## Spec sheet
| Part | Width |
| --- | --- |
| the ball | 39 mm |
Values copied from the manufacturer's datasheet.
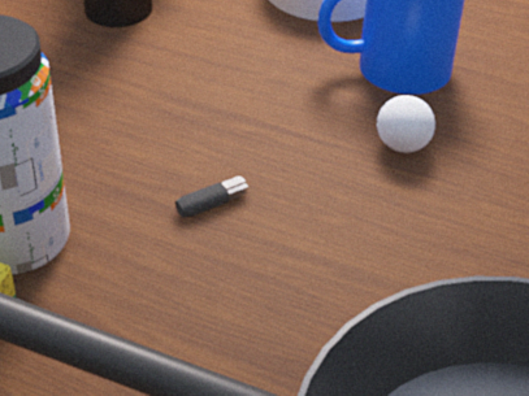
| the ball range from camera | 663 mm |
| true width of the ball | 39 mm |
